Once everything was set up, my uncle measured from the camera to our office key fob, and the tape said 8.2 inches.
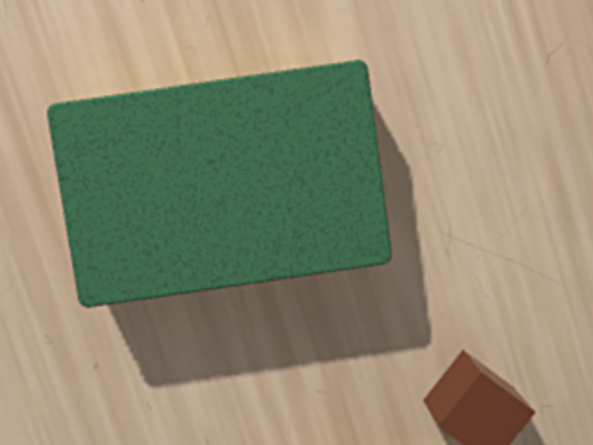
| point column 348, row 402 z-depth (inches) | 12.7 |
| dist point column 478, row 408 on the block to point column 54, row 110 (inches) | 6.8 |
